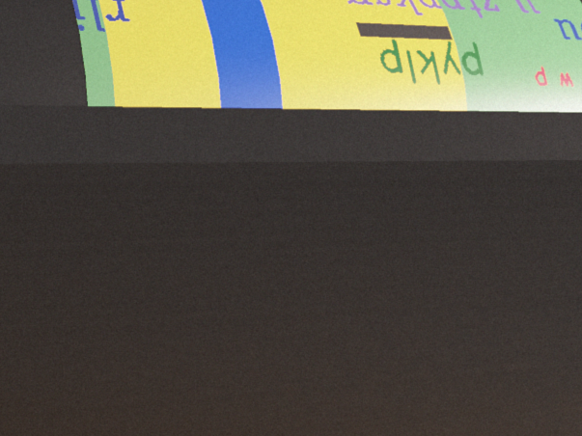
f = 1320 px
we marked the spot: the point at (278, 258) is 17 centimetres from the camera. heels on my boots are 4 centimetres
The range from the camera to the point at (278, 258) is 17 centimetres.
